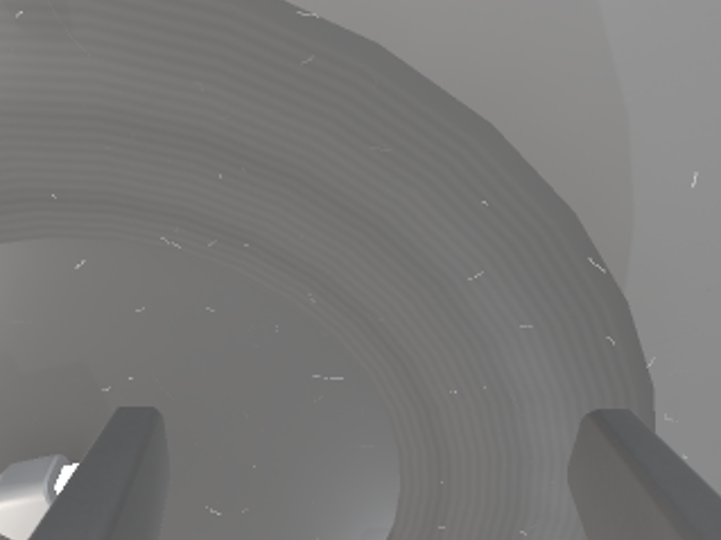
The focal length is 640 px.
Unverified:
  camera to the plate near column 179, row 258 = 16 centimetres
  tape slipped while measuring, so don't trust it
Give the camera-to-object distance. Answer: 12 centimetres
